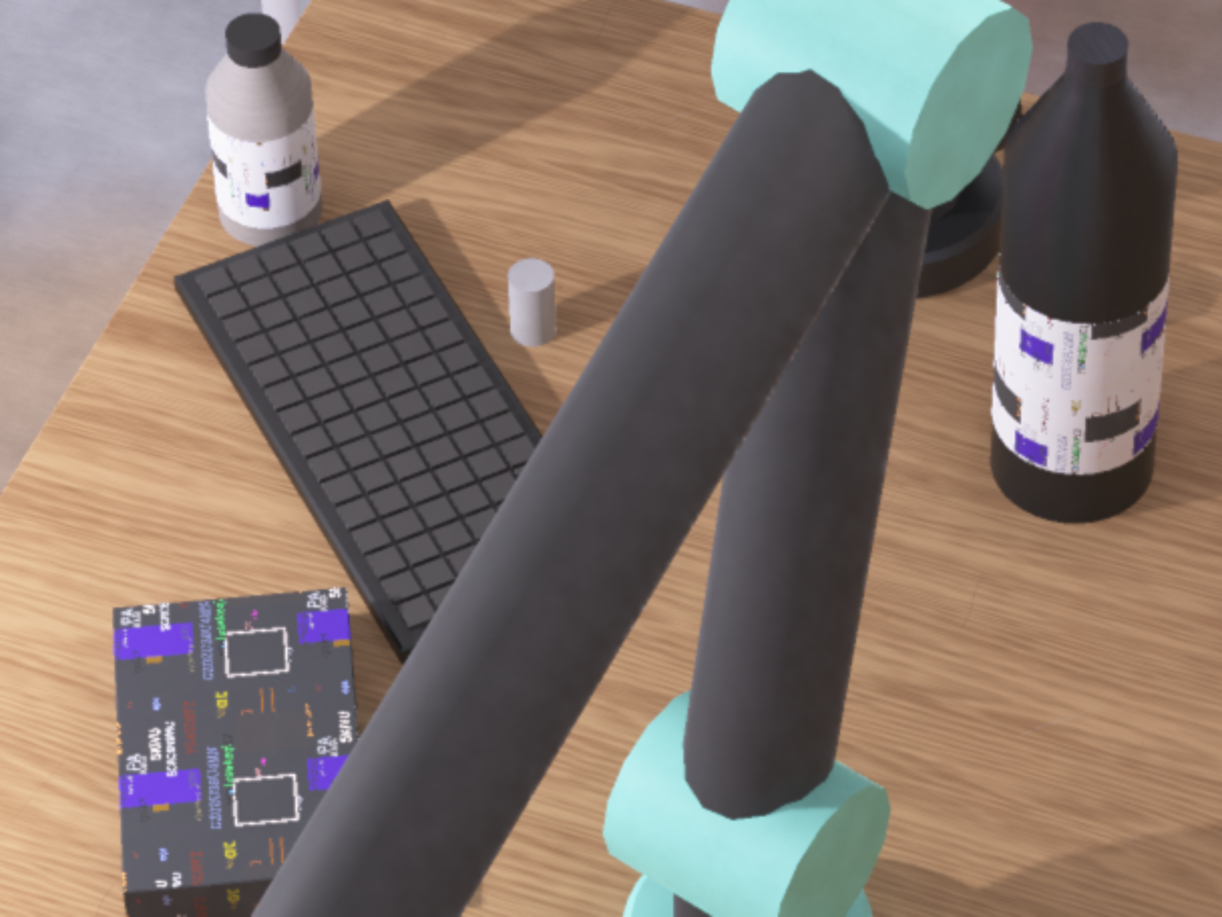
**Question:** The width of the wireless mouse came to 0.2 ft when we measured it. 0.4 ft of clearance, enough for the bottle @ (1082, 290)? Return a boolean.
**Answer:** True

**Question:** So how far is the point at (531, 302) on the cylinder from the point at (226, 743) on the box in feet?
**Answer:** 1.1

